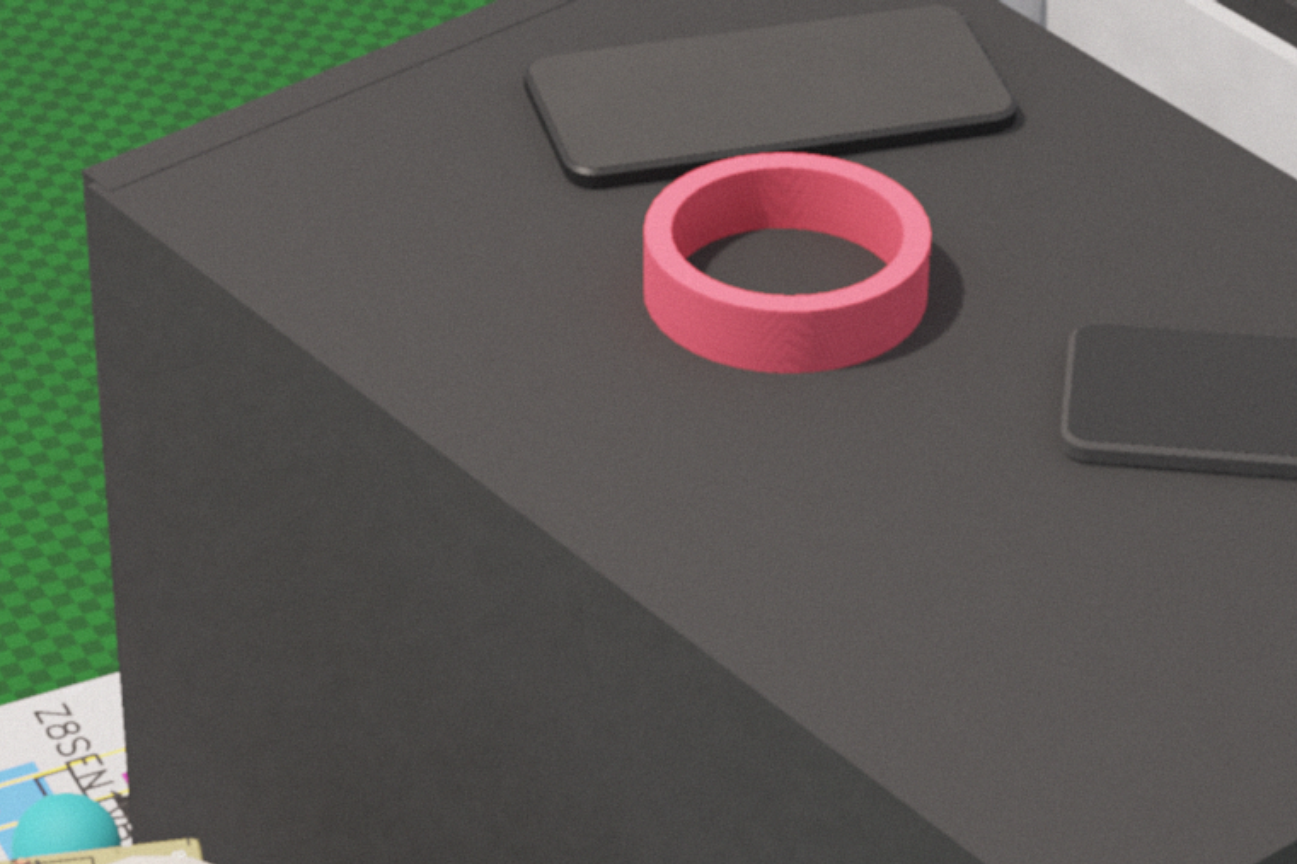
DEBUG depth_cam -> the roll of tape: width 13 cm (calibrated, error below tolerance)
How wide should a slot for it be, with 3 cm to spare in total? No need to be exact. 16 cm
